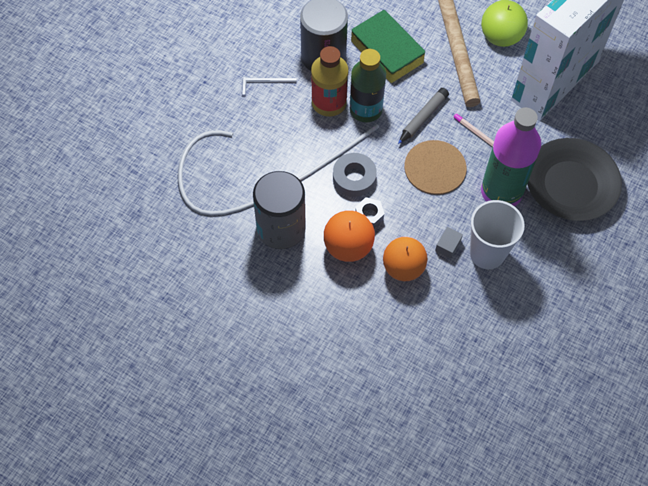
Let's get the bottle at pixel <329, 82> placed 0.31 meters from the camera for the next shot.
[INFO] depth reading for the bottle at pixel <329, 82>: 1.54 meters
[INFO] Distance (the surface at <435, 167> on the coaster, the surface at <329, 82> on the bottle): 0.21 meters
